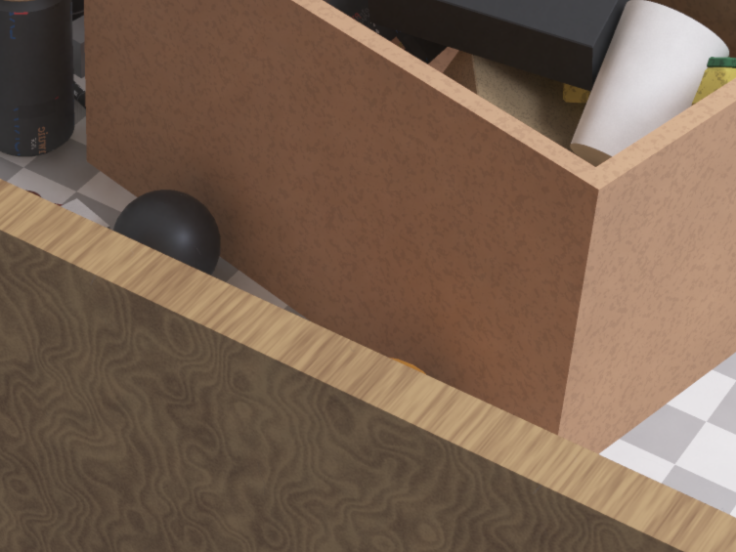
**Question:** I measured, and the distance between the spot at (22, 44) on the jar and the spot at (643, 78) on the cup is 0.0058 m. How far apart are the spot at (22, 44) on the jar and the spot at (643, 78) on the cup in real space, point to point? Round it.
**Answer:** That 0.0058 m doesn't fit this picture. I'd estimate 0.4 m.

